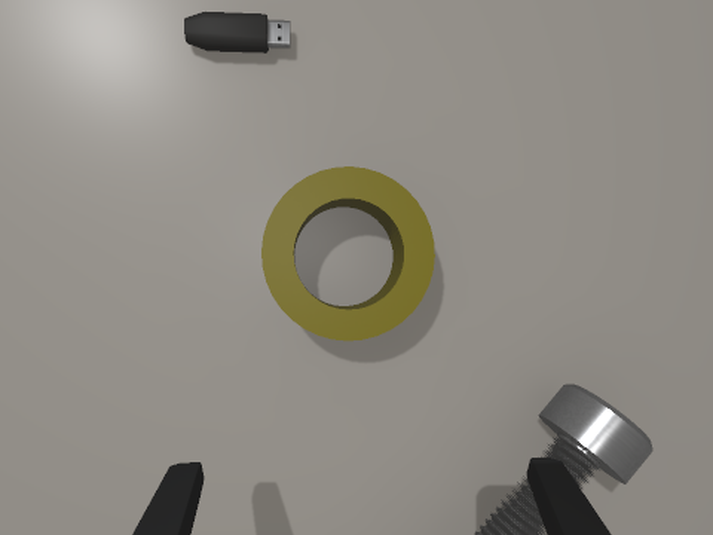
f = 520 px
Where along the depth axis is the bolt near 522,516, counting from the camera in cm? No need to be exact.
15 centimetres
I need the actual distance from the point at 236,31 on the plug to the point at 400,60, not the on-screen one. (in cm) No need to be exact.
5 centimetres
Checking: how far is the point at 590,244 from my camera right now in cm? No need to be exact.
18 centimetres
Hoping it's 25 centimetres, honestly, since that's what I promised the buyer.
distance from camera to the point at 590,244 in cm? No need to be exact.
18 centimetres
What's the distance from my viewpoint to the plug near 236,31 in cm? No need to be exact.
16 centimetres
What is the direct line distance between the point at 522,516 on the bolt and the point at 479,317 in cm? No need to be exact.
6 centimetres
